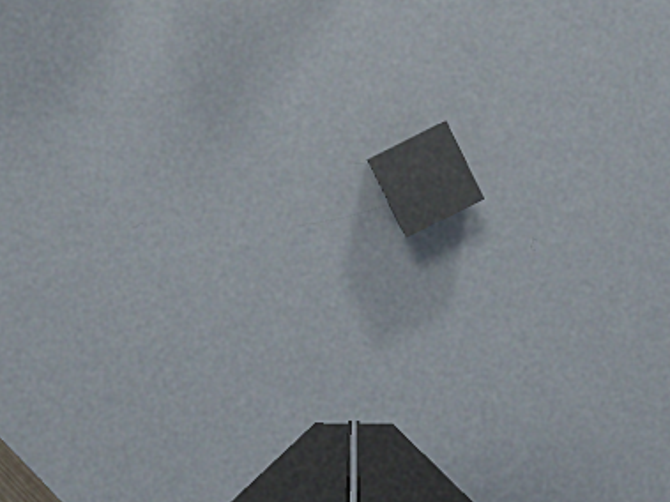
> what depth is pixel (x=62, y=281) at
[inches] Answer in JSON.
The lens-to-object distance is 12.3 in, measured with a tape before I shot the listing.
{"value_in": 12.3}
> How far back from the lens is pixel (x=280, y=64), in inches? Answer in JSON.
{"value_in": 11.6}
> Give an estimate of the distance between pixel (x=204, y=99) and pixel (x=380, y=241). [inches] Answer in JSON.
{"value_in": 4.2}
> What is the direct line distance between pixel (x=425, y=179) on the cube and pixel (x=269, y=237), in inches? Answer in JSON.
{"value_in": 3.3}
